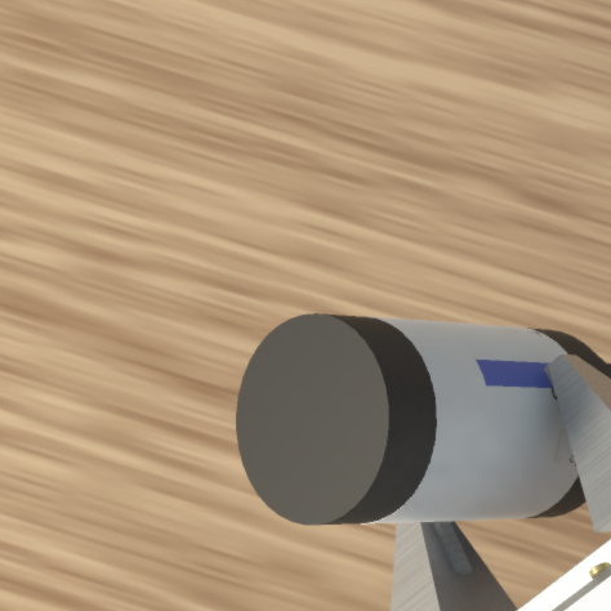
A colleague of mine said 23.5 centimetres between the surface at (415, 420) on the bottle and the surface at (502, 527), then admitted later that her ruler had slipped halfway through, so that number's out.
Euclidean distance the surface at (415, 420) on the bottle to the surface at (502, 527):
13.6 centimetres.
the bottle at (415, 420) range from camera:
46.9 centimetres.
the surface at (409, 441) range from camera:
46.8 centimetres.
